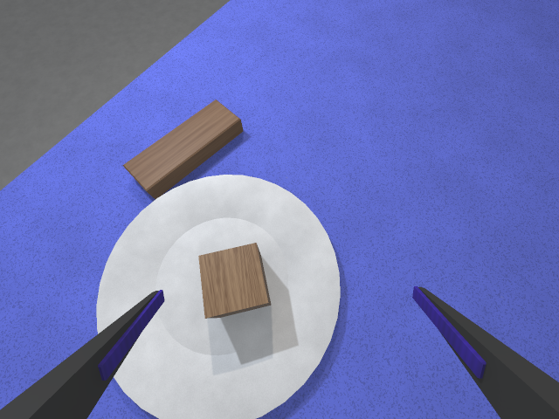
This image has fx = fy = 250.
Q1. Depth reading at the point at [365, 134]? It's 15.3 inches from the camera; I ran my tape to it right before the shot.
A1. 15.3 inches.

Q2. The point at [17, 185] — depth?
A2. 14.3 inches.

